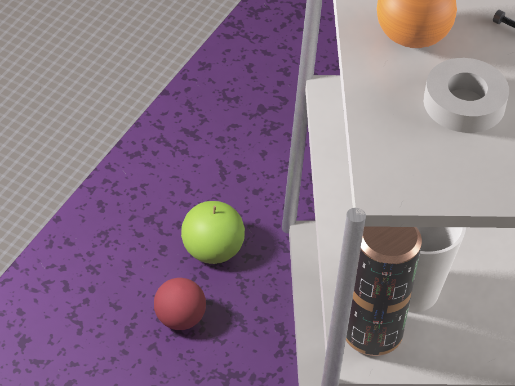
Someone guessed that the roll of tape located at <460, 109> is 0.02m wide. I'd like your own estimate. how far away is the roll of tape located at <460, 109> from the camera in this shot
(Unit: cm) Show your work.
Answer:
Real size ≈ 6.5 cm
Opposite edges: (425, 86), (506, 104)
Size in the image = √((506 − 425)² + (104 − 86)²) = 83 px
Focal length ≈ 1830 px
Distance from the camera = focal length × real size / size in the image = 1830 × 6.5 / 83 = 143.3 cm
